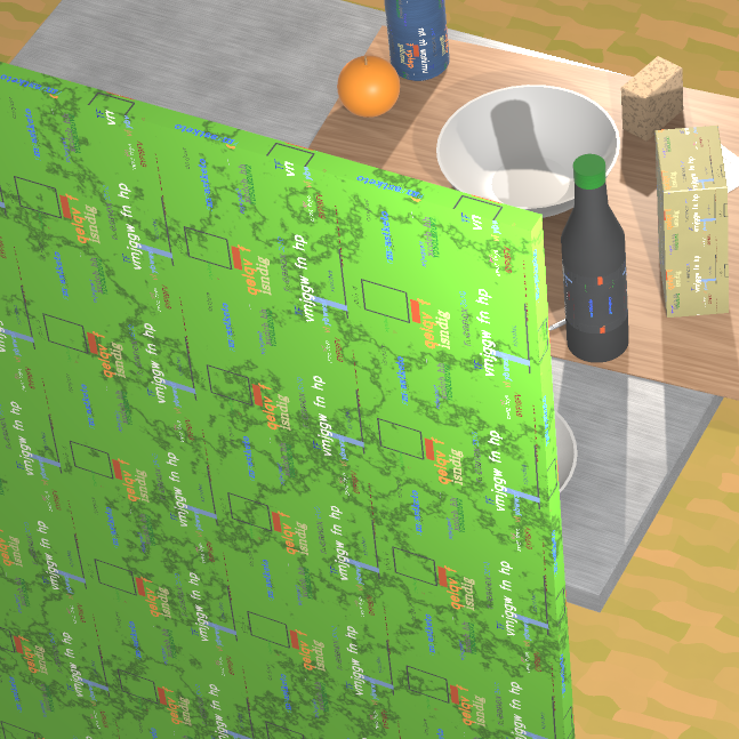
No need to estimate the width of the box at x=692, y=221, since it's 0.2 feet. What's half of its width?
0.1 feet
